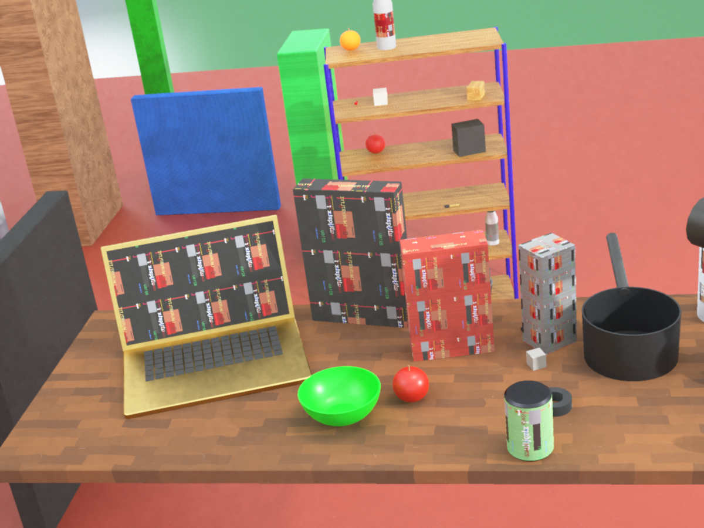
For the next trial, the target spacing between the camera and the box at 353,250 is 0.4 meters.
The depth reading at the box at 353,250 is 2.06 meters.
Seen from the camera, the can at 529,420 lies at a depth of 1.66 meters.
